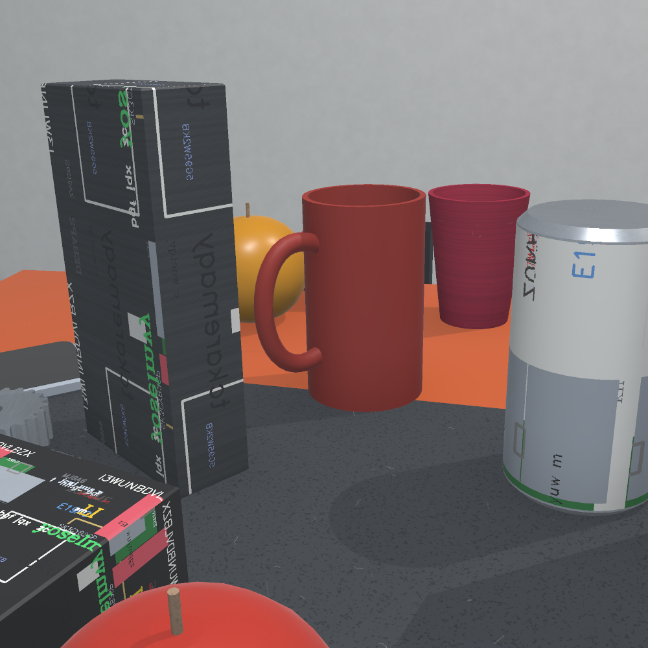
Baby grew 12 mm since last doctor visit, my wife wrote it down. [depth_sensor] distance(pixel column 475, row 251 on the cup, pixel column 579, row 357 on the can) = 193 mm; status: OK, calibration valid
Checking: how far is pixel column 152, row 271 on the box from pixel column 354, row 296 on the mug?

It comes to 105 mm.

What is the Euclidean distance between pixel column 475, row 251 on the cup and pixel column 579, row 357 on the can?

The stated value is 193 mm.

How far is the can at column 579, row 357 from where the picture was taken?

263 mm.

